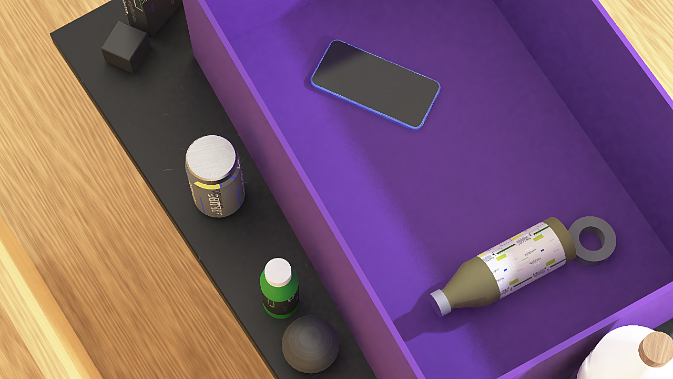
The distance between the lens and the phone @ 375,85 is 1485mm.
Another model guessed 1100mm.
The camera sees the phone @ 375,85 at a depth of 1485mm.
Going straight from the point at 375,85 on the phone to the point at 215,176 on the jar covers 280mm.
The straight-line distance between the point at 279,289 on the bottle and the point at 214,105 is 311mm.
